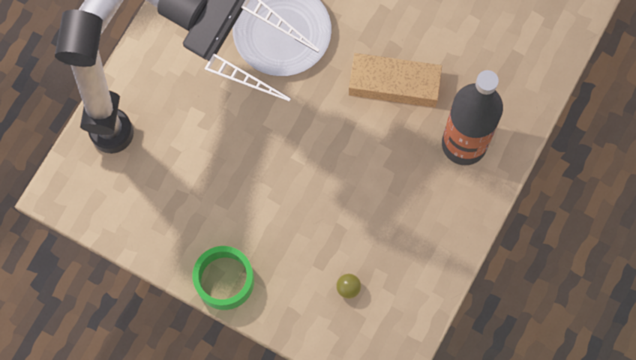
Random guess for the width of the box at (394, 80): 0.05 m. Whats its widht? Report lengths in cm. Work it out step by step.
Depth ≈ 198.8 cm
Opposite edges: (392, 100), (398, 59)
Span in pixels = √((398 − 392)² + (100 − 59)²) = 41 px
Focal length ≈ 1210 px
True span = depth × span in pixels / focal length = 198.8 × 41 / 1210 = 6.7 cm
